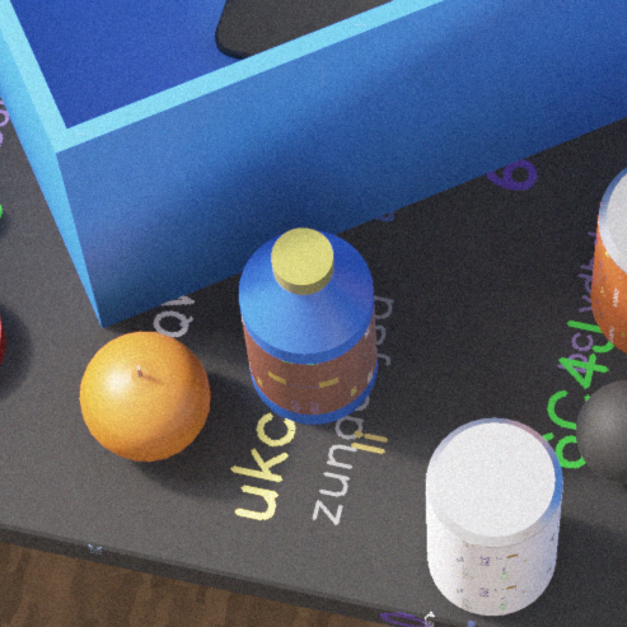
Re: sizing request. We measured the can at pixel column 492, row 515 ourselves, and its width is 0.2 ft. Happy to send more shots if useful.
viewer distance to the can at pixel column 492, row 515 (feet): 5
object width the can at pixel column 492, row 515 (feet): 0.2
